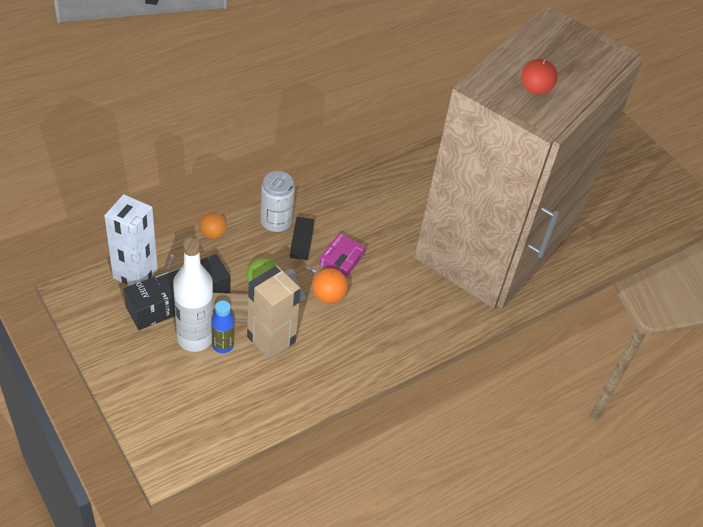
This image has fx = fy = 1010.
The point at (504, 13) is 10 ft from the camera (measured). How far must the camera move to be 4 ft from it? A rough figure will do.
6 ft
